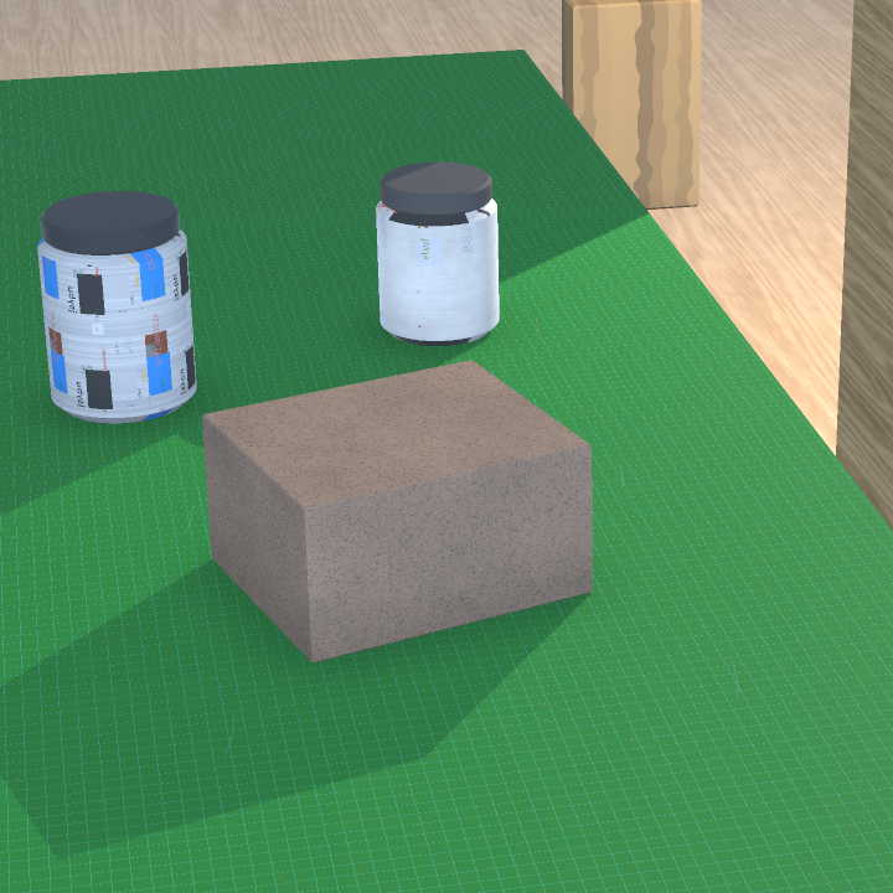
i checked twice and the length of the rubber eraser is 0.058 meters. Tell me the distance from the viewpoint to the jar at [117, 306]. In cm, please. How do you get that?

Real size ≈ 14.4 cm
Edges: (108, 191), (124, 422)
Size in the image = √((124 - 108)² + (422 - 191)²) = 232 px
Focal length ≈ 2560 px
Distance from the camera = focal length × real size / size in the image = 2560 × 14.4 / 232 = 158.9 cm
